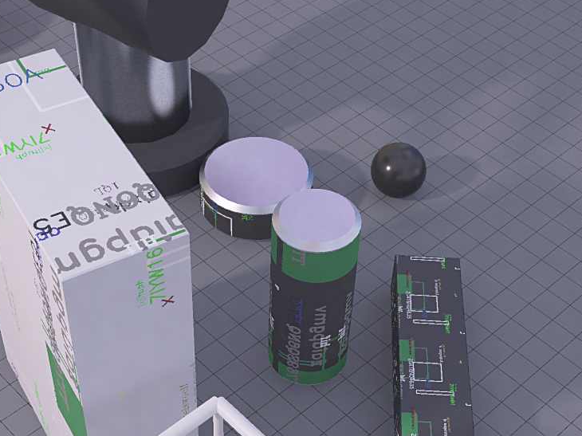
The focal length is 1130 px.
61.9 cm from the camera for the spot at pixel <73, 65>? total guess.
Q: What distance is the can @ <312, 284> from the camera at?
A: I'd say 66.7 cm.
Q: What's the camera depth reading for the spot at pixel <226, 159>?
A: That's 84.5 cm.
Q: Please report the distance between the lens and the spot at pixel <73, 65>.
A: It's 97.8 cm away.
